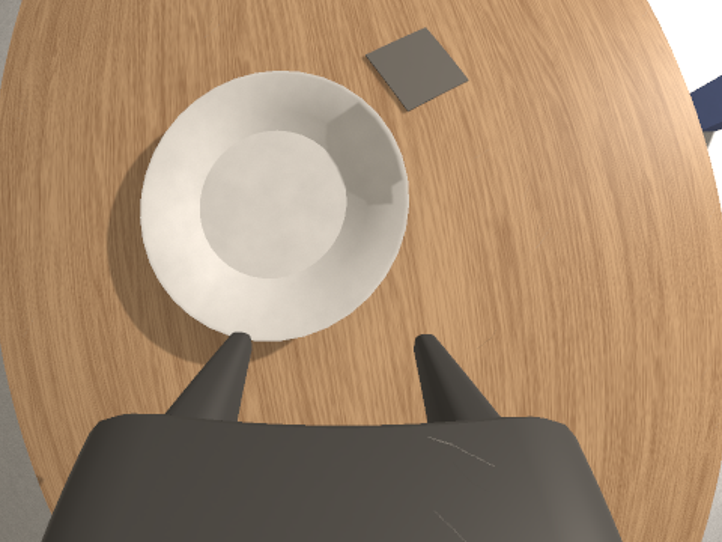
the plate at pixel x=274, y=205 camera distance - 26.2 centimeters
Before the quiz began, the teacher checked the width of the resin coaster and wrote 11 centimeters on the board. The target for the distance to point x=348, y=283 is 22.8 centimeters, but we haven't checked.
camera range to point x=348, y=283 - 25 centimeters
